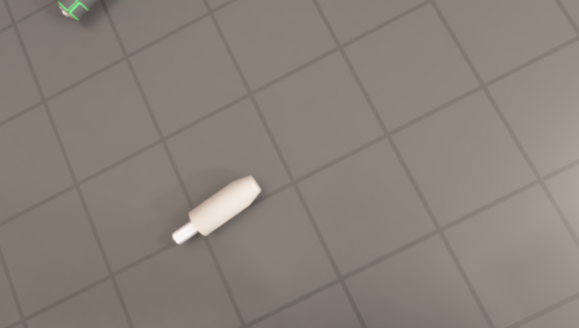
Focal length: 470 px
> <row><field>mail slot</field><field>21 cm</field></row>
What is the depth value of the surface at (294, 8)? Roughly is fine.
About 20 cm from the camera.
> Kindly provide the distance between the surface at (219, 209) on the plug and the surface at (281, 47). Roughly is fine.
7 cm or so.
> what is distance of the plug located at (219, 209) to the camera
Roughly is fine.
Roughly 18 cm.
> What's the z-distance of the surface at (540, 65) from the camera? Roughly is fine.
It's about 18 cm away.
